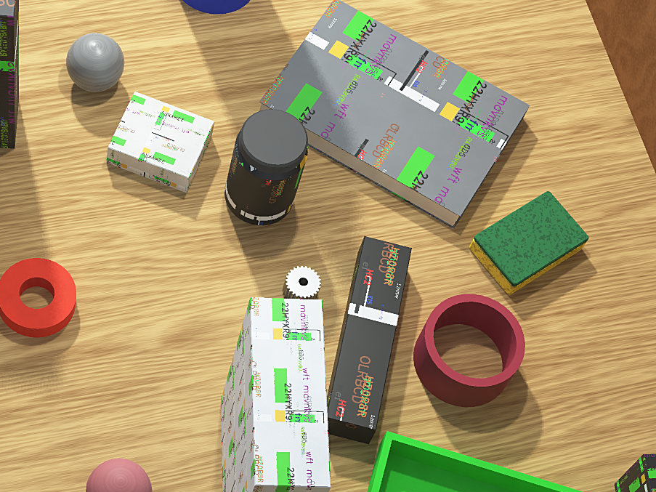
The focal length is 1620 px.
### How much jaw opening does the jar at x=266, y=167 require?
0.06 m

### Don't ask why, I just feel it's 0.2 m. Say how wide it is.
0.06 m

